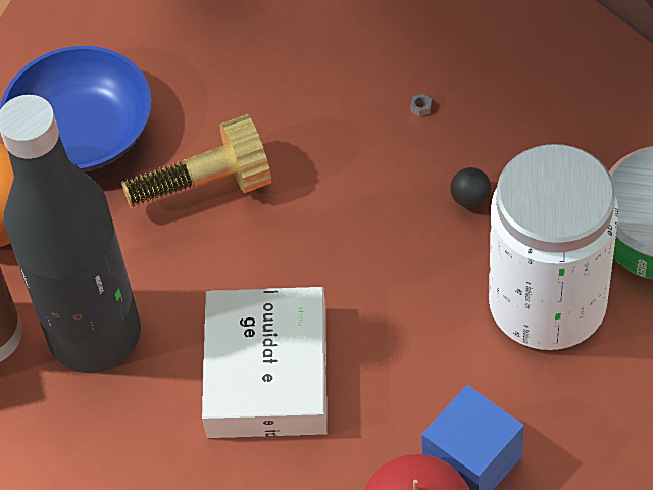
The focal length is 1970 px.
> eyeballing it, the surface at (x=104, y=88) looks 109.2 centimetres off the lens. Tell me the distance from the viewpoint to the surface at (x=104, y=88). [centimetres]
133.5
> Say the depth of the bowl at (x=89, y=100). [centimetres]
133.4
